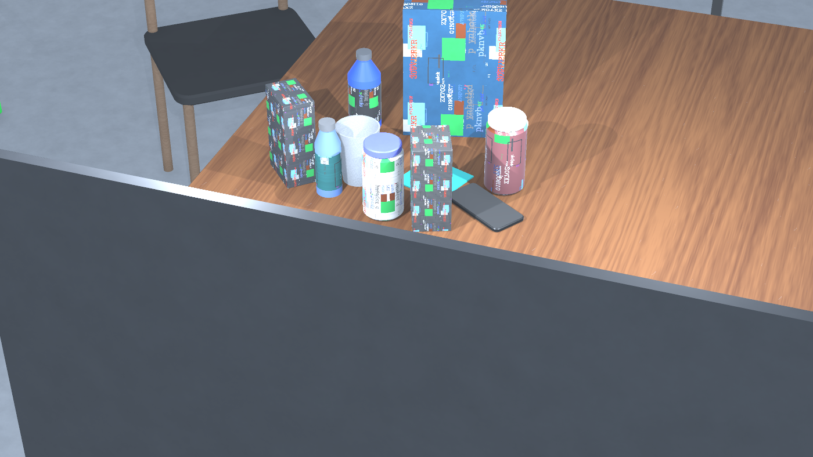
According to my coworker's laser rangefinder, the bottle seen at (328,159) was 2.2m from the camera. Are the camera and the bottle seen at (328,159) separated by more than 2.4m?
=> Nope
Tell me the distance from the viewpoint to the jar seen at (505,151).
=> That's 2.2m.
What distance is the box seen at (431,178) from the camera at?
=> That's 2.1m.
